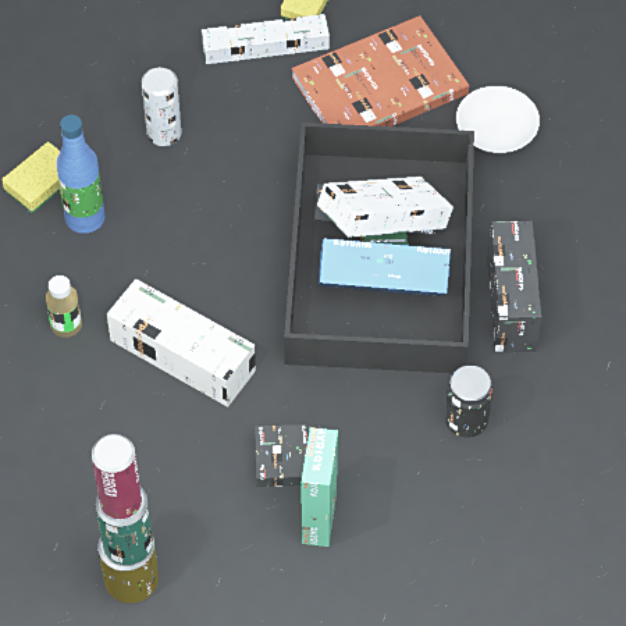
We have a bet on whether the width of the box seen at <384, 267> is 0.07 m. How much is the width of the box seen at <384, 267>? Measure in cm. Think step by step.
Distance ≈ 316.0 cm
Opposite edges: (382, 291), (386, 244)
Apparent size = √((386 − 382)² + (291 − 244)²) = 47 px
Focal length ≈ 2220 px
True size = distance × apparent size ÷ focal length = 316.0 × 47 ÷ 2220 = 6.7 cm
